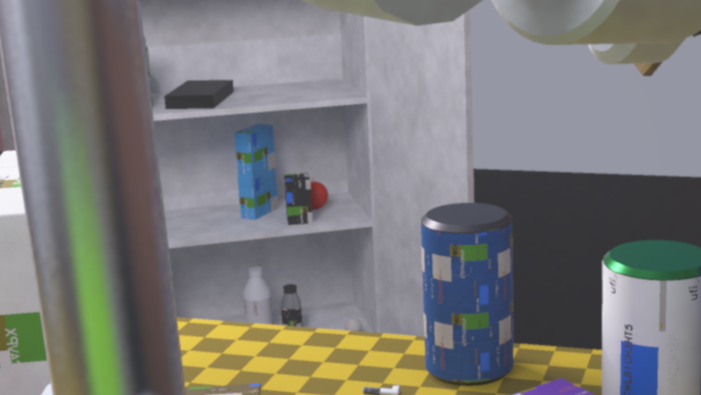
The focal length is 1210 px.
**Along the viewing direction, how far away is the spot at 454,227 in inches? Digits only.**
33.2

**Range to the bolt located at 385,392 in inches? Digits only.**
33.7

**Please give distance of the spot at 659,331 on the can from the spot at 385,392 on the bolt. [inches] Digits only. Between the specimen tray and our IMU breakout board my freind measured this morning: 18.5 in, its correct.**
7.9

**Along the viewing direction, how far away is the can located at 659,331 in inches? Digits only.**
30.4

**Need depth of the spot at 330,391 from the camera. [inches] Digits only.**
34.6

